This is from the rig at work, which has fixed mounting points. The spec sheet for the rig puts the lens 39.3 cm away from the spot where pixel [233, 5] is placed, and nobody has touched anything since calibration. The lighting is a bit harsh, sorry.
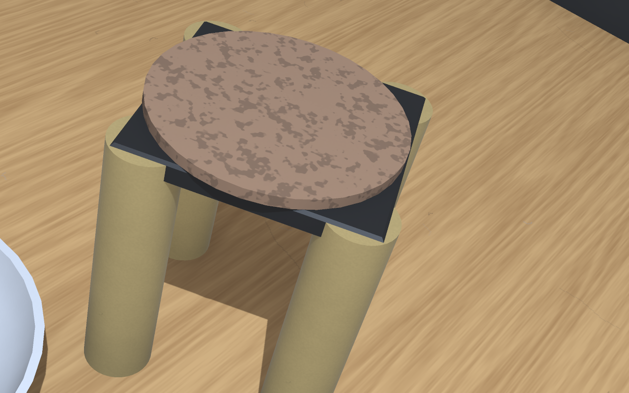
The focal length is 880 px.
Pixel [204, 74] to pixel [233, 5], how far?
around 19.1 cm
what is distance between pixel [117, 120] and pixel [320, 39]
around 20.5 cm
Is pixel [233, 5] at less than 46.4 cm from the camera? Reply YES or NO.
YES
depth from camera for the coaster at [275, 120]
around 20.4 cm
